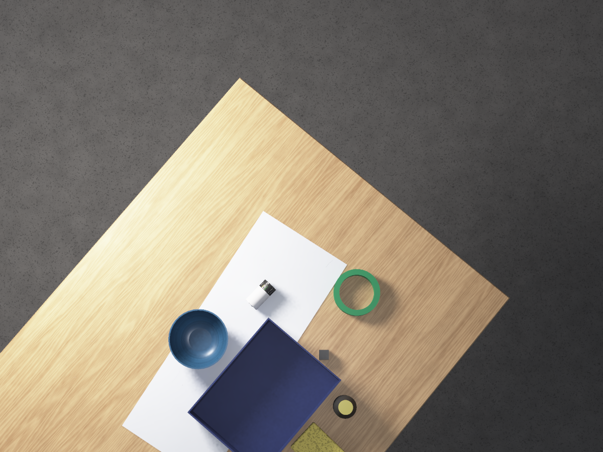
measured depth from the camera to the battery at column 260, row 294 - 2.31m
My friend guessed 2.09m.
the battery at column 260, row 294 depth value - 2.31m
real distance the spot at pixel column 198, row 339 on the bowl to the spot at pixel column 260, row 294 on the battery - 0.17m
